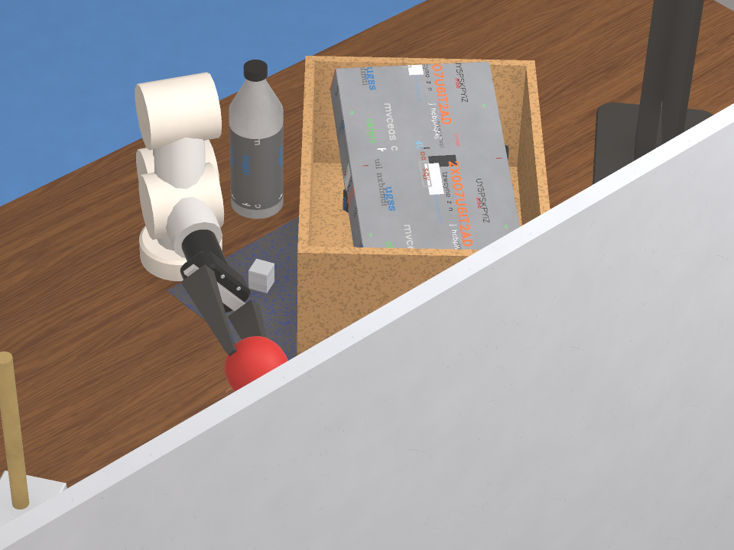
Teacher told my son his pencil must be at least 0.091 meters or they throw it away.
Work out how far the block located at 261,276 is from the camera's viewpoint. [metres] approx. 2.64 meters
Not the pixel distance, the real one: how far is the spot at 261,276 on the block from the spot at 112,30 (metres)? approx. 1.97 meters
